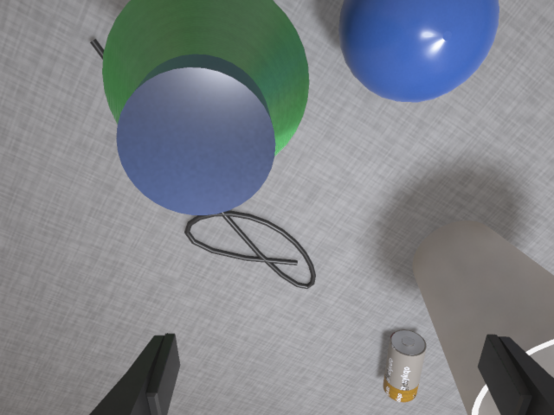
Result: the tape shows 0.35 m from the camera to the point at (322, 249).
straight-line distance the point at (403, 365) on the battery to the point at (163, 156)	0.344 m.
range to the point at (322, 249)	0.35 m.
